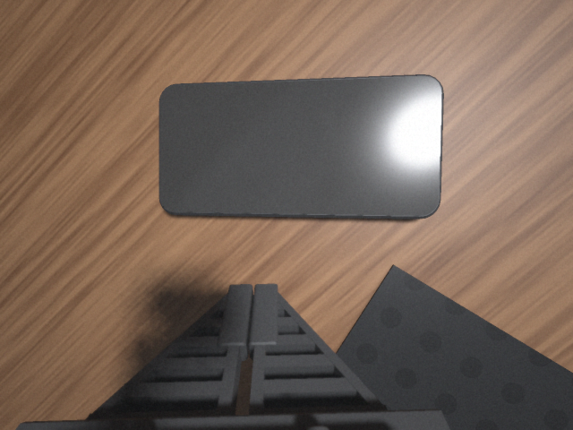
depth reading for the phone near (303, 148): 14 cm.
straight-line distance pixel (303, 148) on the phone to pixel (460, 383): 16 cm.
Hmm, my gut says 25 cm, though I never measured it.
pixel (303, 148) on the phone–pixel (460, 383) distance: 16 cm.
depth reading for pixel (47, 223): 17 cm.
